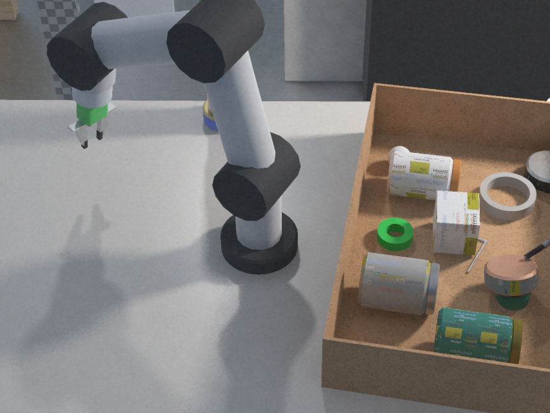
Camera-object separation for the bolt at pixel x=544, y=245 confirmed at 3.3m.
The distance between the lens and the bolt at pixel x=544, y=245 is 3.3m.
